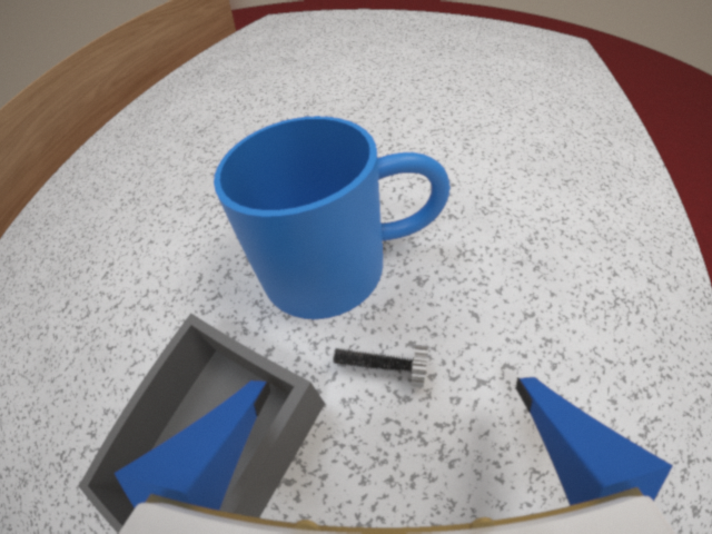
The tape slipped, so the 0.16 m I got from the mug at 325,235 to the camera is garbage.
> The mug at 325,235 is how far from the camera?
About 0.138 m.
